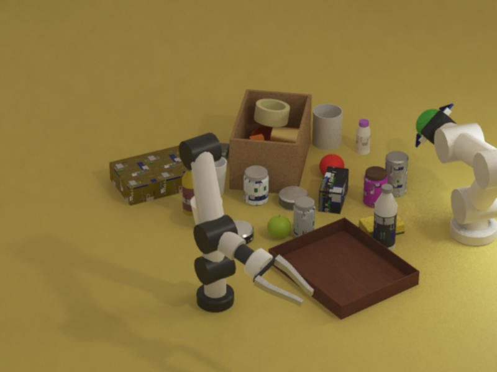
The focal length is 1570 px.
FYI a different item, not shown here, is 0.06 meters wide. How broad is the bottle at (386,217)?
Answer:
Approximately 0.06 meters.
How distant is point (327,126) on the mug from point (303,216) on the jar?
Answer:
Approximately 0.49 meters.
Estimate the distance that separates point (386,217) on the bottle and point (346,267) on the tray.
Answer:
Approximately 0.17 meters.
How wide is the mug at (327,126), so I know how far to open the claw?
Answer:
Approximately 0.09 meters.
